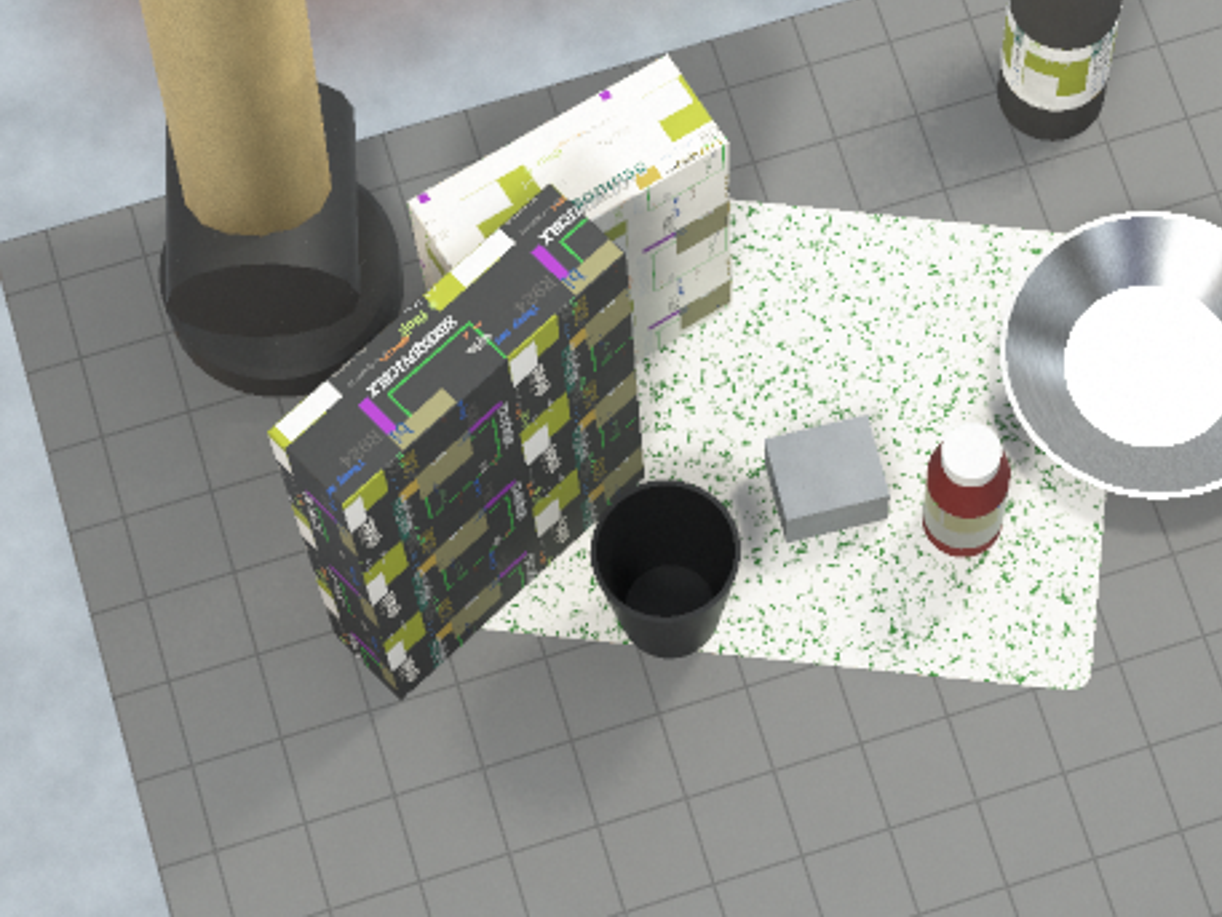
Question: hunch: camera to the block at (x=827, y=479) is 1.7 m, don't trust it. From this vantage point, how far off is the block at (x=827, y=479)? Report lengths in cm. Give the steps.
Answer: Real size ≈ 5.8 cm
Endpoints: (775, 491), (881, 465)
Size in the image = √((881 − 775)² + (491 − 465)²) = 109 px
Focal length ≈ 3950 px
Depth = focal length × real size / size in the image = 3950 × 5.8 / 109 = 210.2 cm
